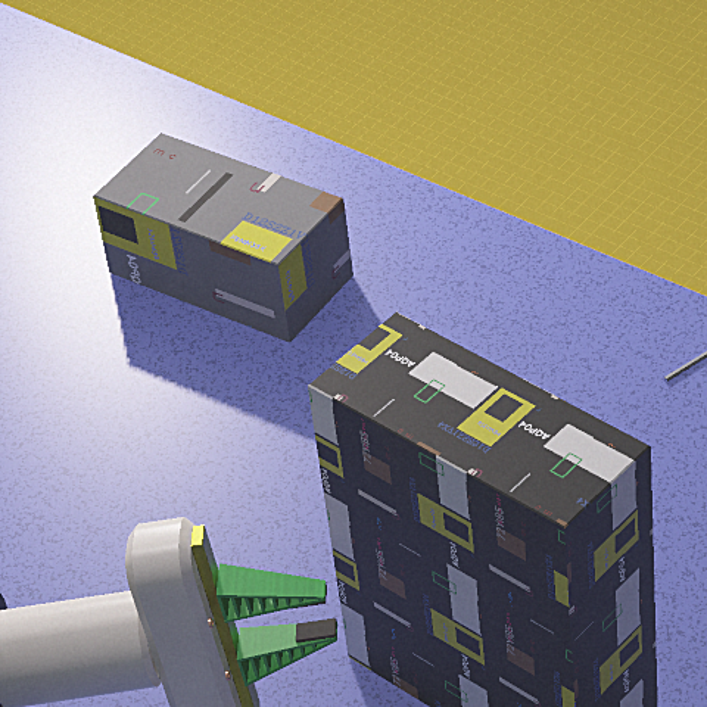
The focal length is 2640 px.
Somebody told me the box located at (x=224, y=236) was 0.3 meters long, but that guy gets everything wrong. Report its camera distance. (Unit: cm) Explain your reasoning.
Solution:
Real size ≈ 16.1 cm
Endpoints: (100, 189), (347, 282)
Size in the image = √((347 - 100)² + (282 - 189)²) = 264 px
Distance from the camera = focal length × real size / size in the image = 2640 × 16.1 / 264 = 161.0 cm
